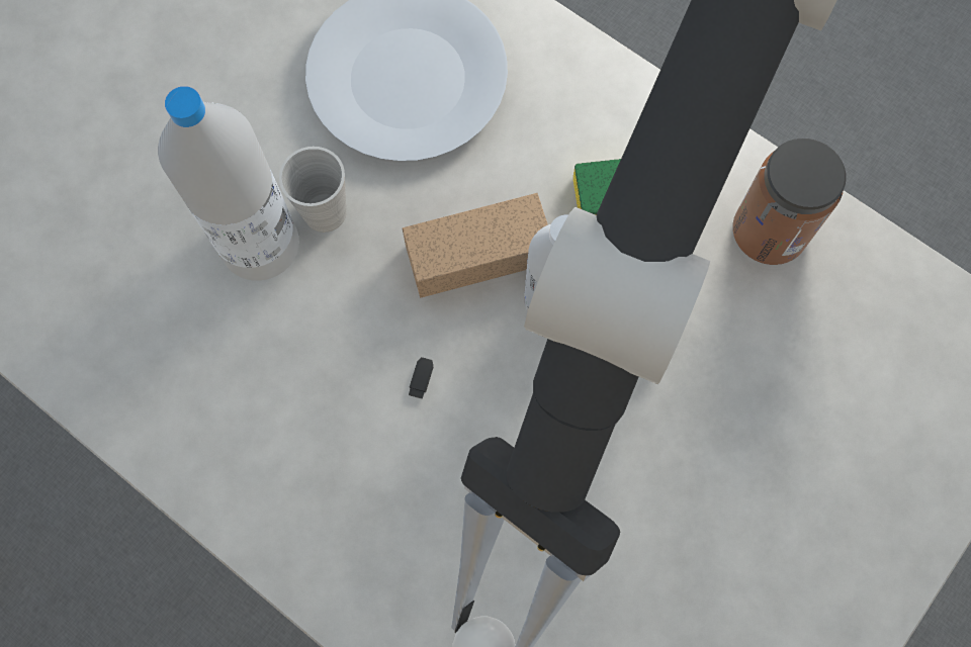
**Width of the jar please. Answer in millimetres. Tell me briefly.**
Around 81 mm across.

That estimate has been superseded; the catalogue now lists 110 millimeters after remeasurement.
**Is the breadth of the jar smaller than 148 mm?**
Yep

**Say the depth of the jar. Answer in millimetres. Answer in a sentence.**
That's 1399 mm.

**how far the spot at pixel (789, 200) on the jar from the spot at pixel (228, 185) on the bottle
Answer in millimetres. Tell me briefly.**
720 mm

